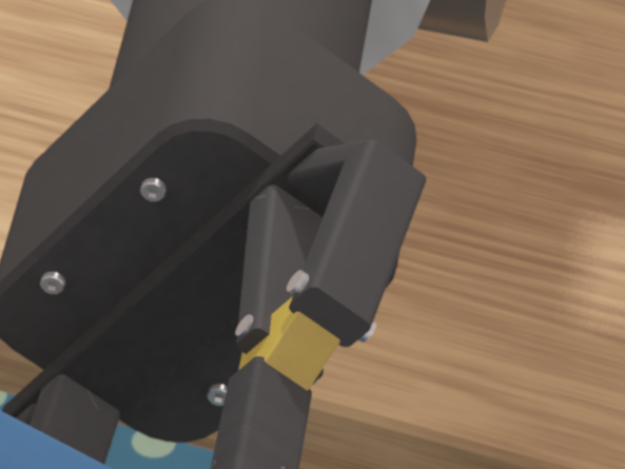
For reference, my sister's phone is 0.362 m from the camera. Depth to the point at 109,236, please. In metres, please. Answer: ~0.656 m
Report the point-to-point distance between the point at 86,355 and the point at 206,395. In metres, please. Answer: ~0.028 m
